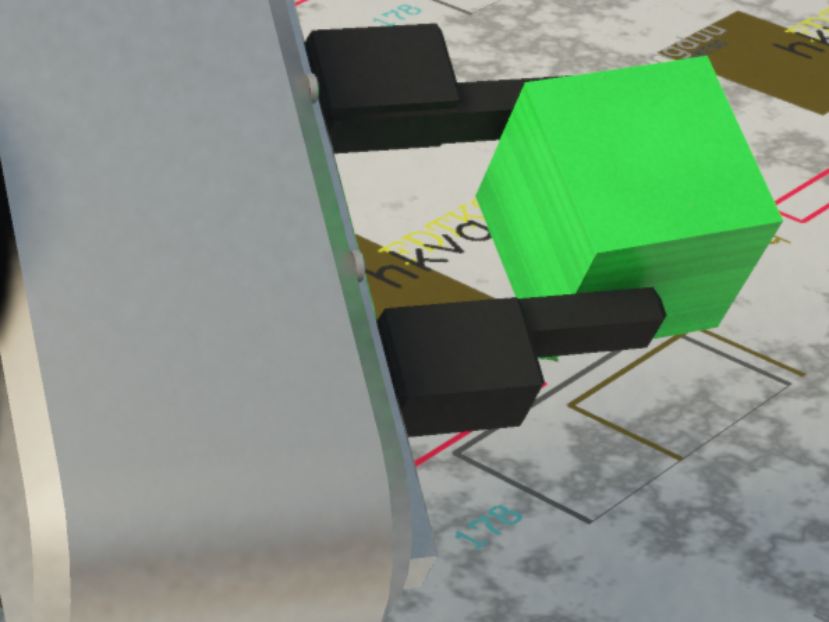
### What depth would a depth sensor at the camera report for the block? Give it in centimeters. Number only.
44.2

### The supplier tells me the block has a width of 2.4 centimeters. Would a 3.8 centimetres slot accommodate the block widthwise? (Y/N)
Y

